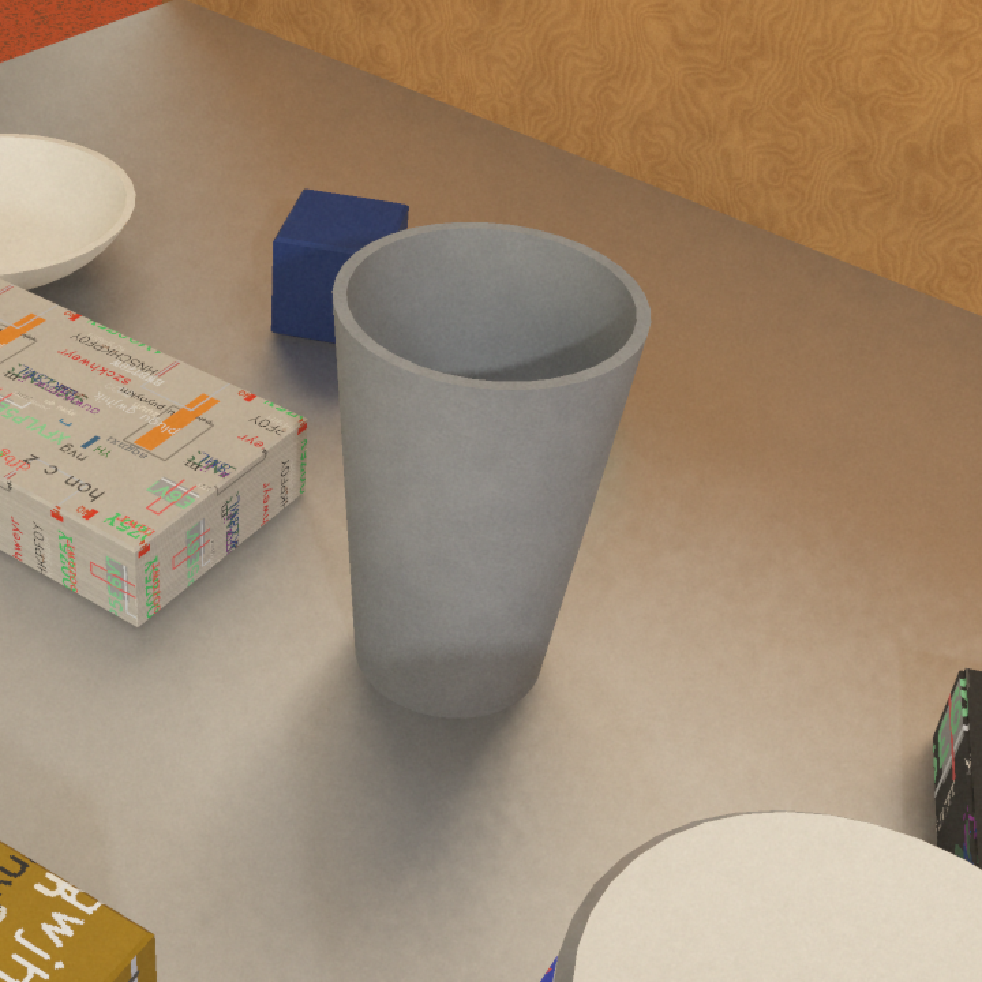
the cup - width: 5.8 centimetres
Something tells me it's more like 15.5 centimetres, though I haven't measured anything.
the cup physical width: 5.8 centimetres
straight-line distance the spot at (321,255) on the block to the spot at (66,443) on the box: 11.6 centimetres
